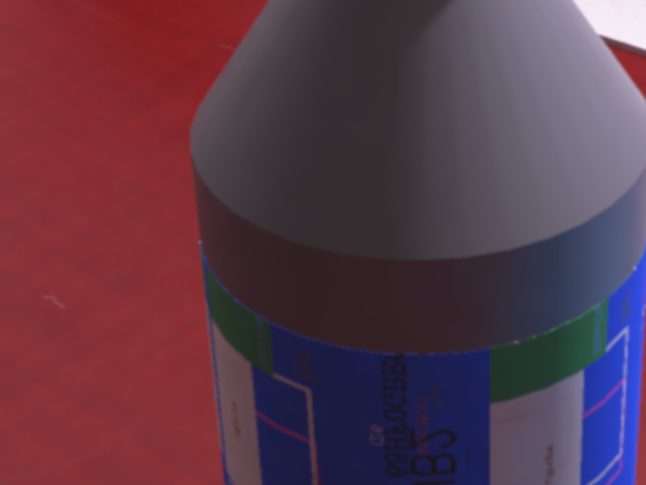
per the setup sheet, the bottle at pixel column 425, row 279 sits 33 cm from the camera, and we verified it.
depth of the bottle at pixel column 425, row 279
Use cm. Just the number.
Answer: 33
